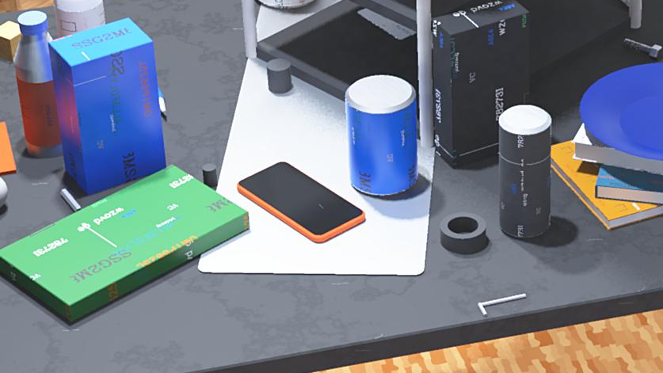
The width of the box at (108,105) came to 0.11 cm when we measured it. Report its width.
About 0.11 m, going by the photo. Is 0.11 cm a typo?
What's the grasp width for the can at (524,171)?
0.05 m.
